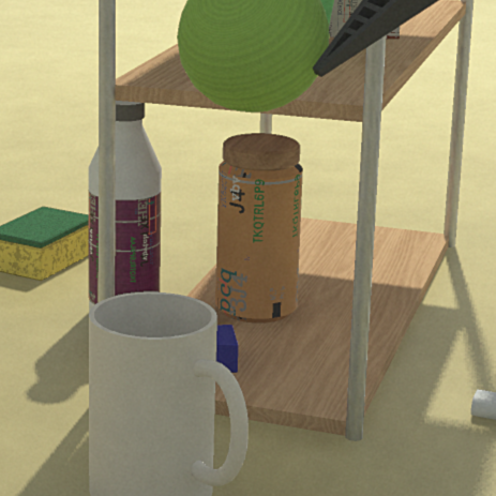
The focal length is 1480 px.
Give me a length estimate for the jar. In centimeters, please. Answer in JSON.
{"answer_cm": 14.5}
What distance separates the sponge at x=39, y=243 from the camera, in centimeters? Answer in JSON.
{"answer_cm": 124.2}
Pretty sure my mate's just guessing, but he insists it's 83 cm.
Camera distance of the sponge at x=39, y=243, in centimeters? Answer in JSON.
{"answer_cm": 124.2}
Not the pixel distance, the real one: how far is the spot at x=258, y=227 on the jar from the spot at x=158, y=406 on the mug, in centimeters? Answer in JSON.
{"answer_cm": 29}
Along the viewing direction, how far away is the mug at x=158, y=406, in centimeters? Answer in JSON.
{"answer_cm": 84.7}
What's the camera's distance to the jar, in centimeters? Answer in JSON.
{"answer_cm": 110.6}
